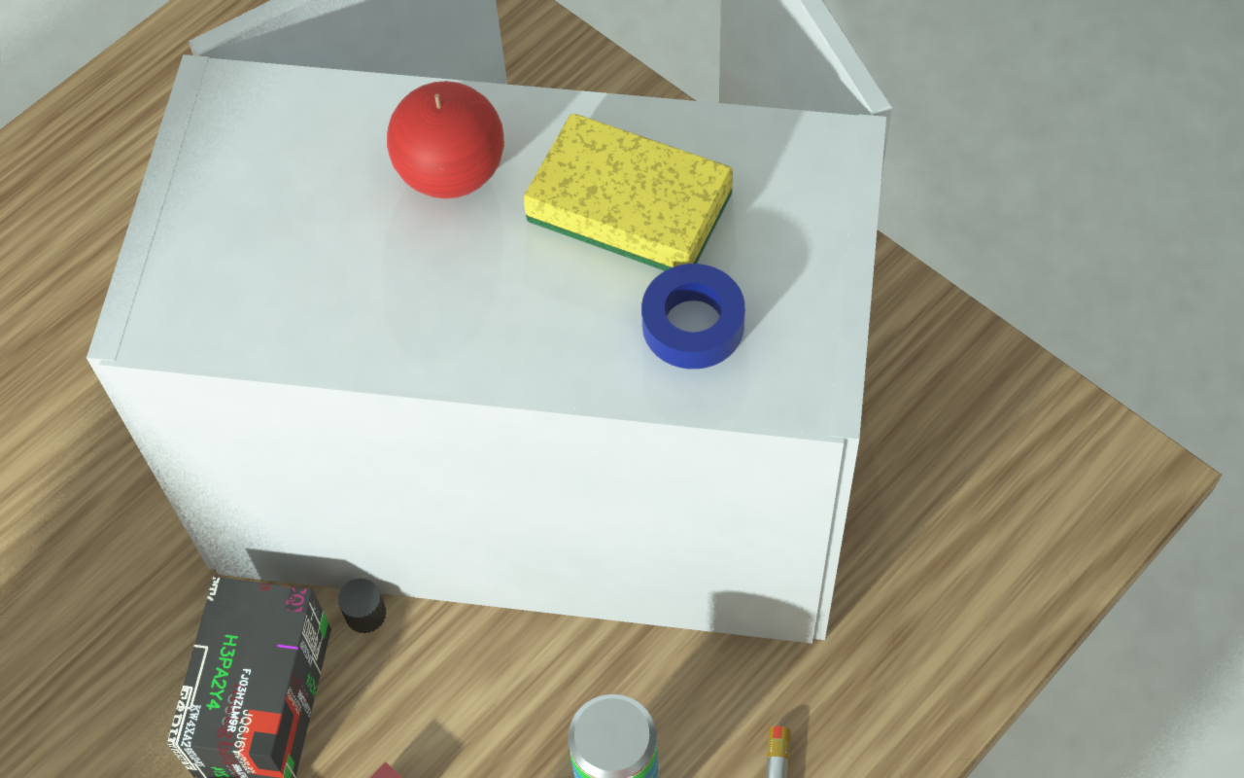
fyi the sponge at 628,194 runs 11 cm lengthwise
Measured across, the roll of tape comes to 6 cm.
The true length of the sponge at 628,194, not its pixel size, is 11 cm.
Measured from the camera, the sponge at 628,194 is 108 cm away.
